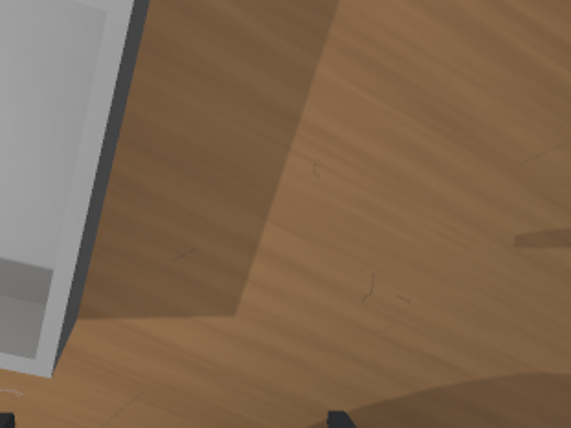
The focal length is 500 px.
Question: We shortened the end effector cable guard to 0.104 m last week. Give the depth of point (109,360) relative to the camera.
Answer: 0.169 m

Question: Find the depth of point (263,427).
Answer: 0.188 m

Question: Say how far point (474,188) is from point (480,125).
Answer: 0.02 m

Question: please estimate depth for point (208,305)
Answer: 0.166 m

